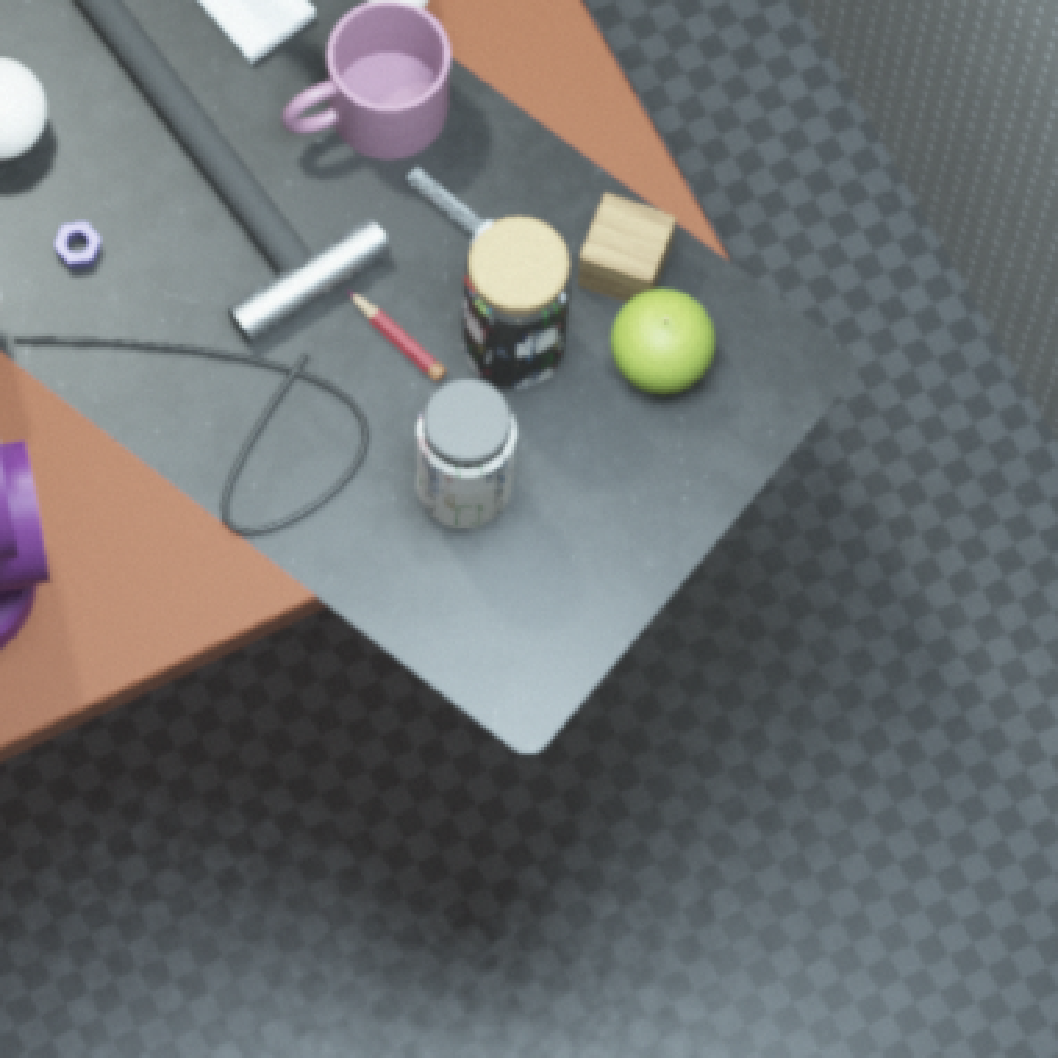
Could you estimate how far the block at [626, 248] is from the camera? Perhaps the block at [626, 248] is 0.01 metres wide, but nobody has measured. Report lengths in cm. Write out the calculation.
Actual size ≈ 5.0 cm
Edges: (589, 239), (663, 263)
Size in the image = √((663 − 589)² + (263 − 239)²) = 78 px
Focal length ≈ 5460 px
Distance from the camera = focal length × actual size ÷ size in the image = 5460 × 5.0 ÷ 78 = 350.0 cm
